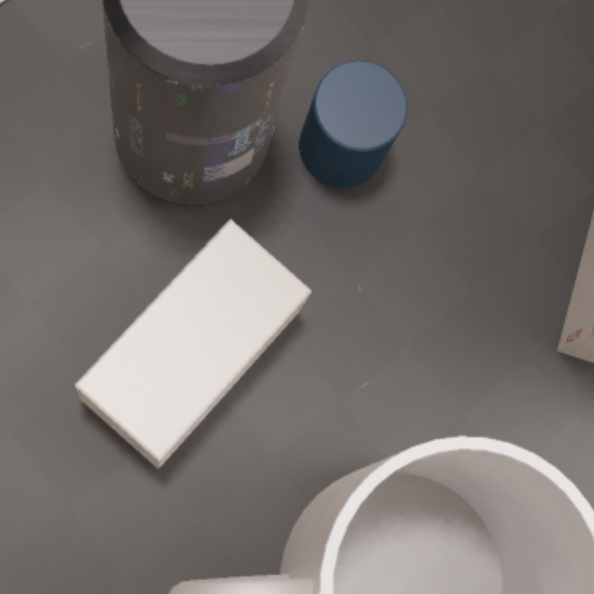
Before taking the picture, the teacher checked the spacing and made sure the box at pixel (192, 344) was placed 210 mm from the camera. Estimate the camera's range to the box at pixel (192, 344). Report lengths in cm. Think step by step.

Depth = 21.0 cm, as given
Answer: 21.0 cm
